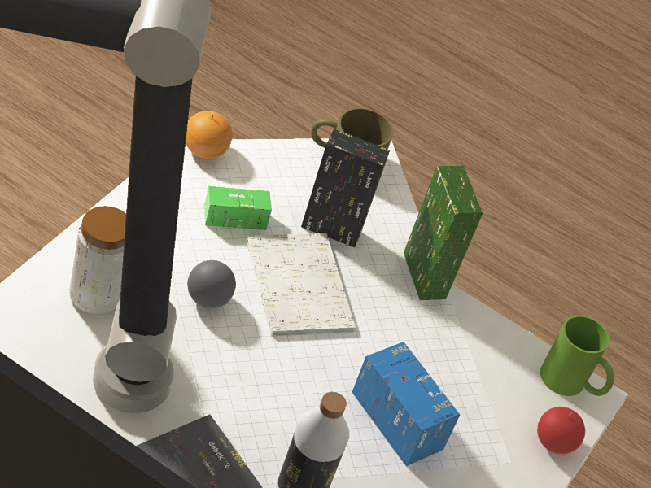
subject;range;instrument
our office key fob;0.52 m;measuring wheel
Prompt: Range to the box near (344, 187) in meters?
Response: It's 2.16 m away.

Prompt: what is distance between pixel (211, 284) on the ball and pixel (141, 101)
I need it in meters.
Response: Looks like 0.5 m.

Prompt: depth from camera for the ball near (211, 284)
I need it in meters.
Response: Estimated at 2.05 m.

